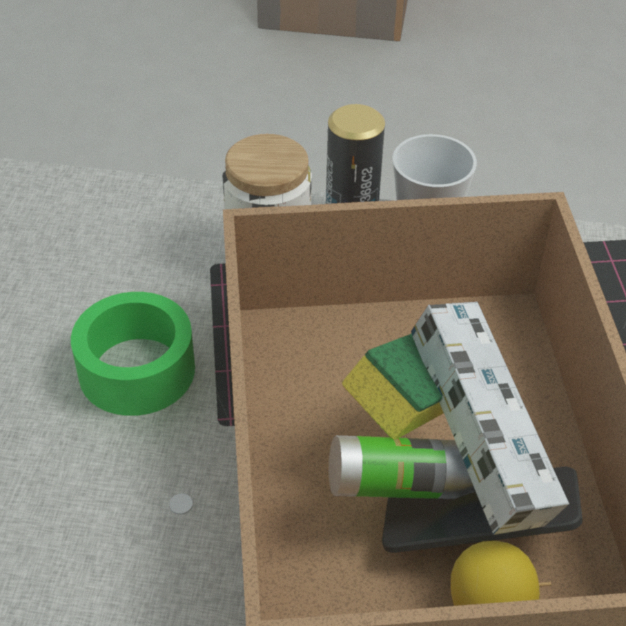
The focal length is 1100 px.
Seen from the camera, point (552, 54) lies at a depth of 258.8cm.
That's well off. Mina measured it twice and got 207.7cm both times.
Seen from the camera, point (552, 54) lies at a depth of 207.7cm.
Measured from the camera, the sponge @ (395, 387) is 64.4cm away.
